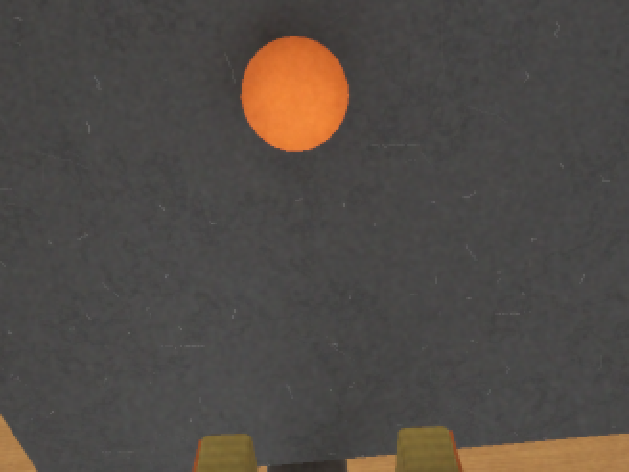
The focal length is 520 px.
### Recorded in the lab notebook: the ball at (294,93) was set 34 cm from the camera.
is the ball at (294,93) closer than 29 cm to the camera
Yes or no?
No

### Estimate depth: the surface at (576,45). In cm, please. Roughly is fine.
40

